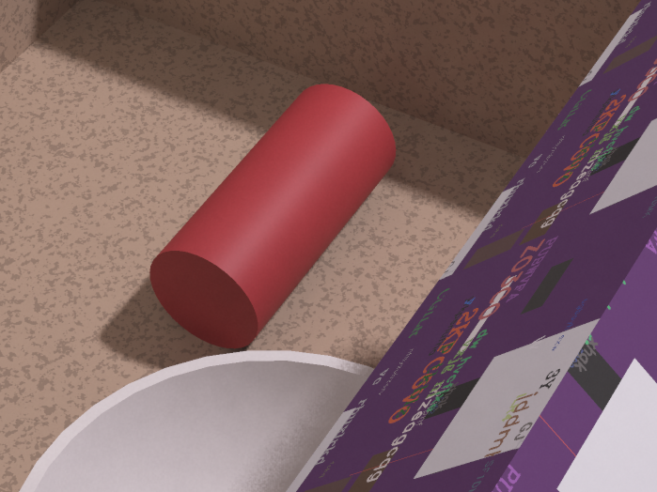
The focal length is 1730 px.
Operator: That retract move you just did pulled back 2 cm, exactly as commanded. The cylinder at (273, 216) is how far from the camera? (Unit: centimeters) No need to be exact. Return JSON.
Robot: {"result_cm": 42}
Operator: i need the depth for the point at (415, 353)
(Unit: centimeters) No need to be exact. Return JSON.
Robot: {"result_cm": 24}
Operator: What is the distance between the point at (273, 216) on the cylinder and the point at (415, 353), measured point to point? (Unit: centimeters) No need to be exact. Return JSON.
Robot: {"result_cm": 18}
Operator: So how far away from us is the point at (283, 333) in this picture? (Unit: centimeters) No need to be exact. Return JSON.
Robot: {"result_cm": 44}
